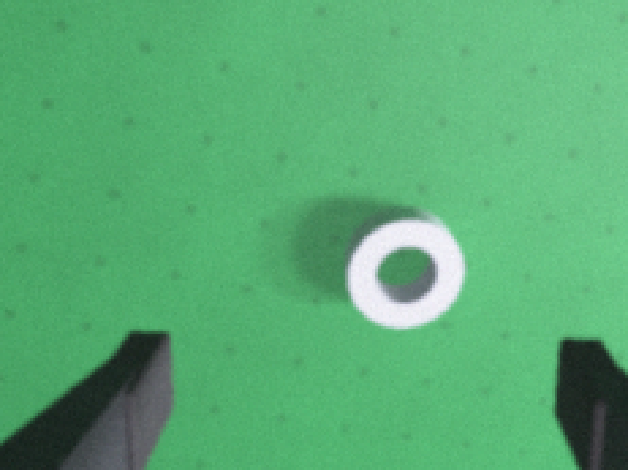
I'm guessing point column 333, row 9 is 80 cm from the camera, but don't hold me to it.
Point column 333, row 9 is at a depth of 29.1 cm.
